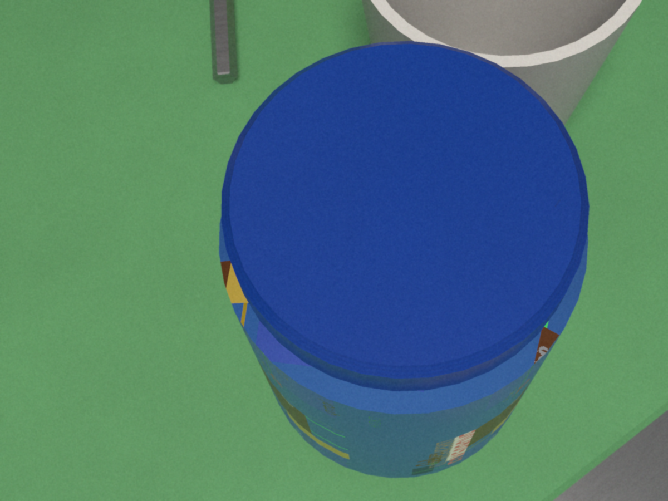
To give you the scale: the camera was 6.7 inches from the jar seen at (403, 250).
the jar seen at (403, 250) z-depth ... 6.7 inches.
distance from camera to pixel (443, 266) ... 6.6 inches.
